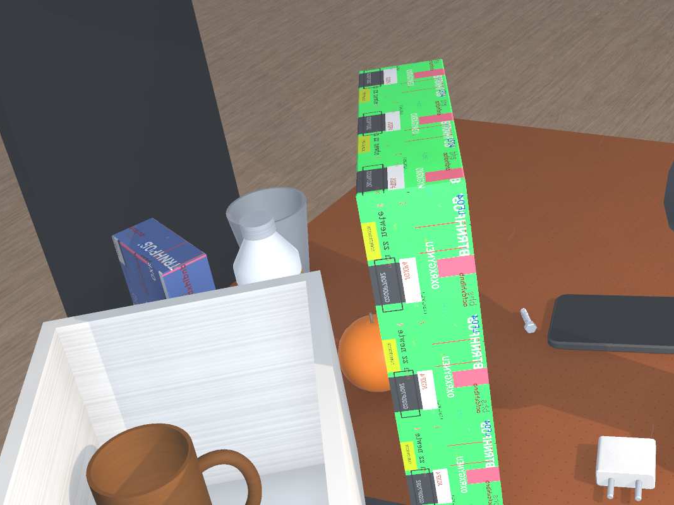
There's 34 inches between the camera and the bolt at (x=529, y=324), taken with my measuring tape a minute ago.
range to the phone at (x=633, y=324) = 33.1 inches
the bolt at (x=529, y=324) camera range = 34 inches
